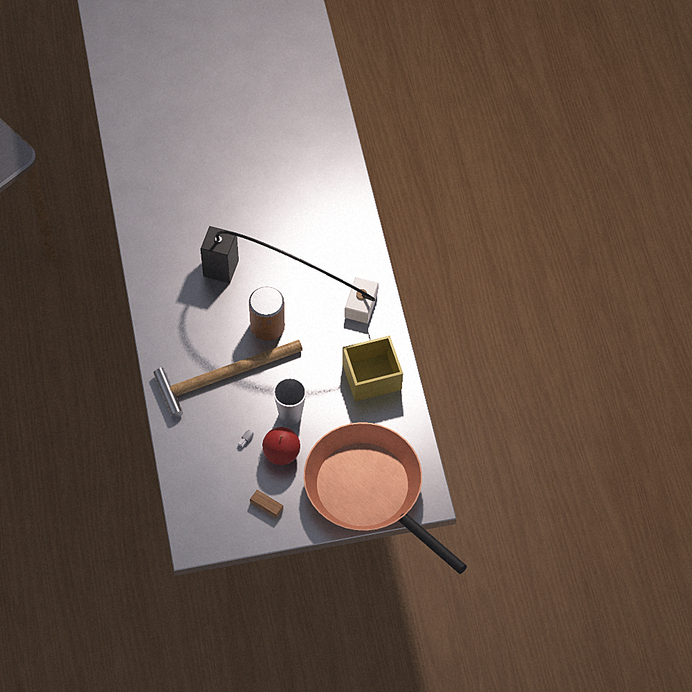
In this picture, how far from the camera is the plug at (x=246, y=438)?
around 3.61 m
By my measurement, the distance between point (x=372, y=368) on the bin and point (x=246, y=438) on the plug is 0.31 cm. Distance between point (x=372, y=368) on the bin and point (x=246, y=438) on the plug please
0.31 cm can't be right. It looks like about 0.31 m.
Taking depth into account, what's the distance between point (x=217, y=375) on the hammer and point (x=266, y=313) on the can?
around 0.17 m
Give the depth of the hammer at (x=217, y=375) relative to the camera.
around 3.67 m
